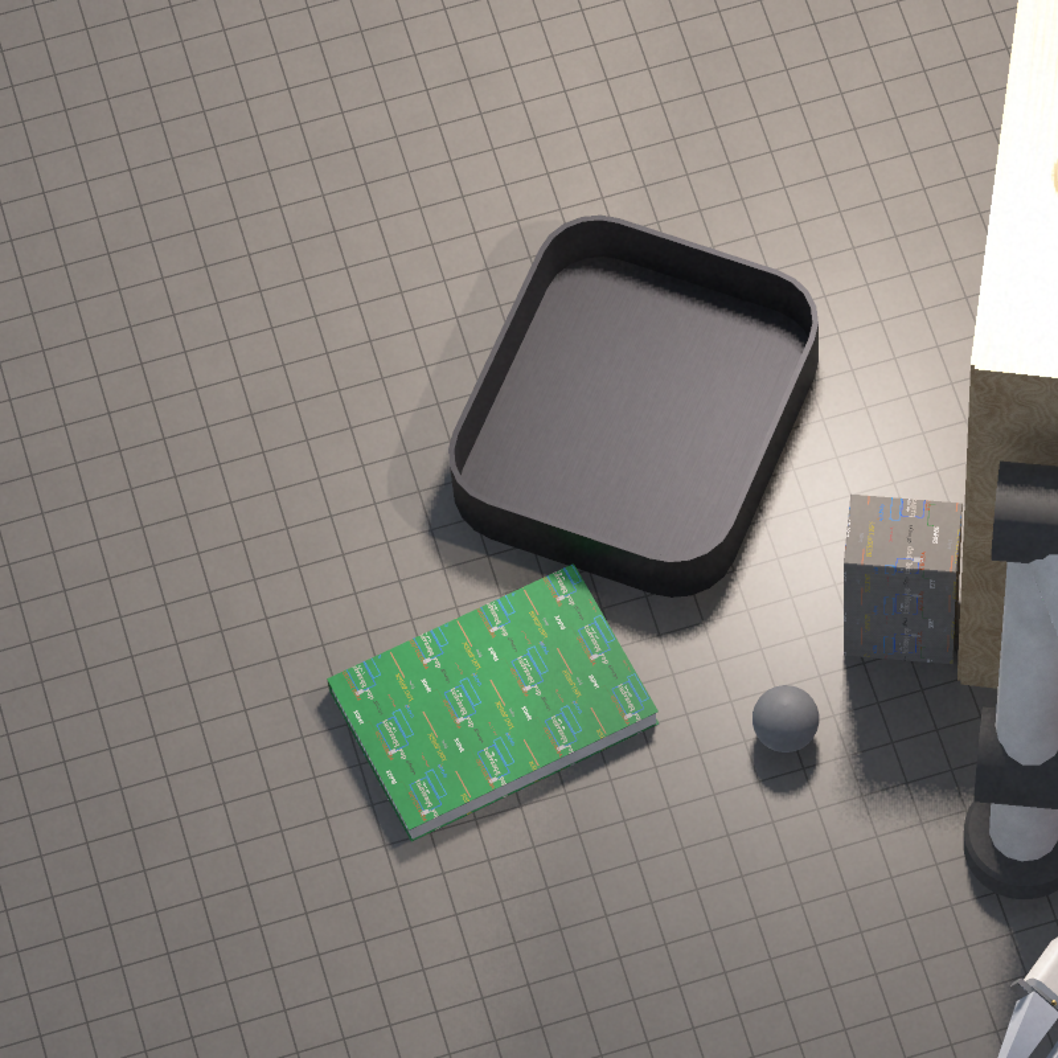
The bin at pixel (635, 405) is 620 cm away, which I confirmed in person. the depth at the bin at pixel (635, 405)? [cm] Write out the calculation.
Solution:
Depth = 620.0 cm (your figure)
So the depth is 620.0 cm.
